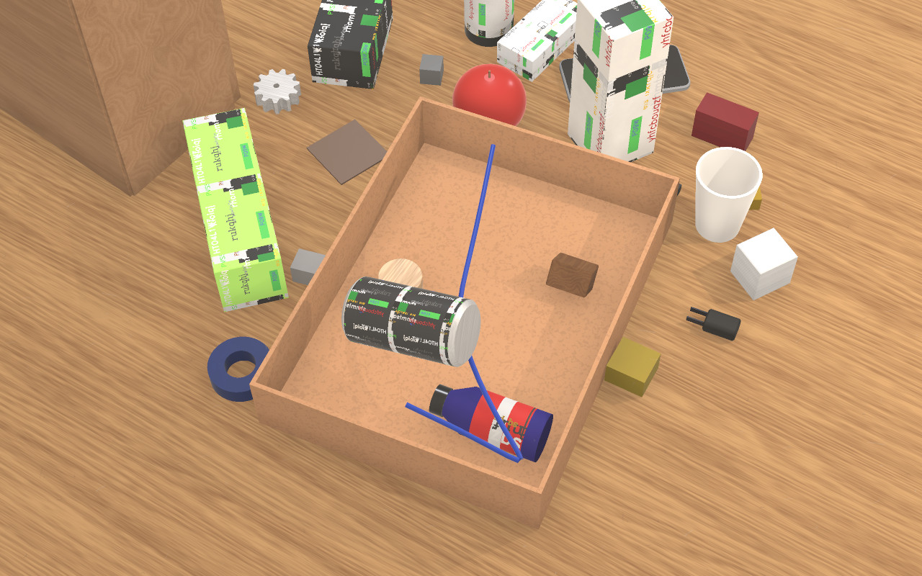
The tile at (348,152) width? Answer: Close to 0.07 m.
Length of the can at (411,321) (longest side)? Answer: Roughly 0.13 m at its longest.
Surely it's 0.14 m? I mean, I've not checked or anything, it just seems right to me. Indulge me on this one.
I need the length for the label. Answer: around 0.13 m
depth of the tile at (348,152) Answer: Depth: 1.64 m.
